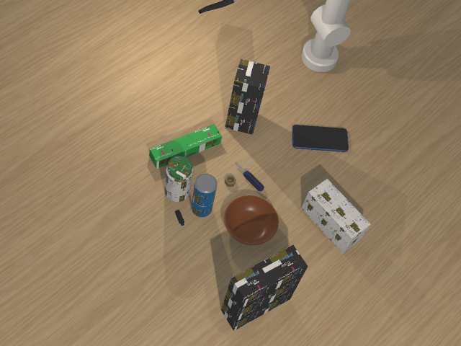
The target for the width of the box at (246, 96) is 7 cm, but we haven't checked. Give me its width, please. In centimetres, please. Something like 8 cm.
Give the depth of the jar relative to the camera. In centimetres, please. 173 cm or so.
